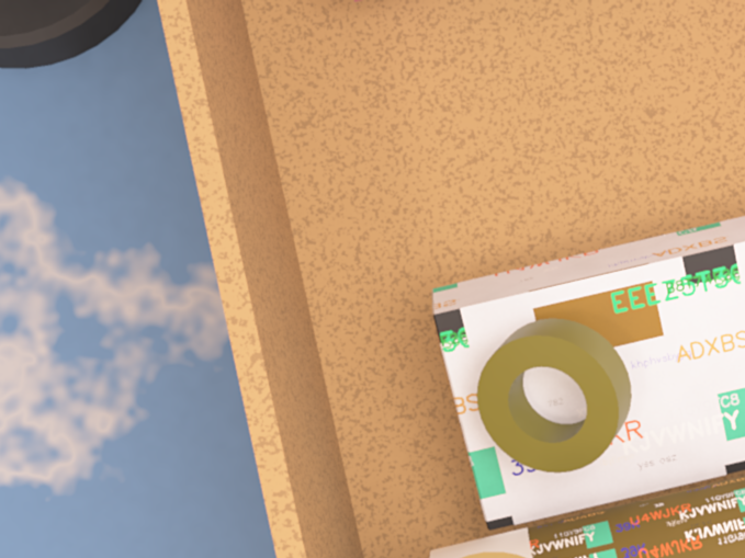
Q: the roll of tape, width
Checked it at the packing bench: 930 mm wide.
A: About 57 mm, going by the photo. Is 930 mm a typo?
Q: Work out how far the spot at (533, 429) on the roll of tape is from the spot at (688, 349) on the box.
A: About 71 mm
